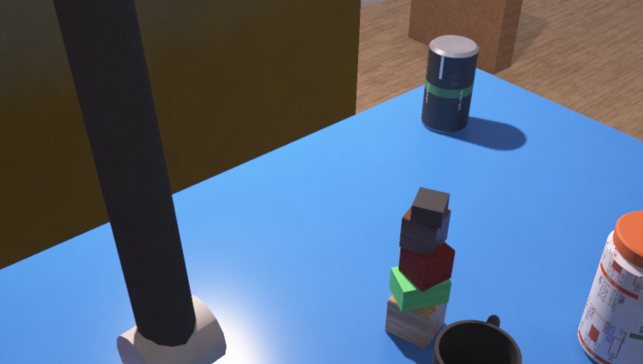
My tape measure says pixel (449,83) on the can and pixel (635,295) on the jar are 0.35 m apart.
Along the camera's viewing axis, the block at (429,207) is 0.49 m out.
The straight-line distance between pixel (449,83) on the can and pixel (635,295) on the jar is 0.35 m.
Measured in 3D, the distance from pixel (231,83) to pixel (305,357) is 0.54 m.
